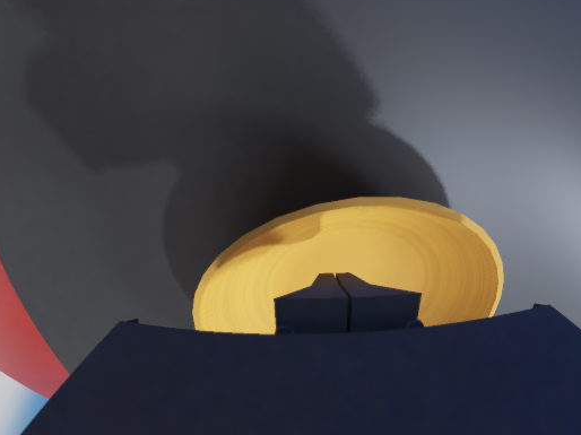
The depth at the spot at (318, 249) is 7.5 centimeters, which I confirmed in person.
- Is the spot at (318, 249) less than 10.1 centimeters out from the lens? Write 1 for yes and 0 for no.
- 1
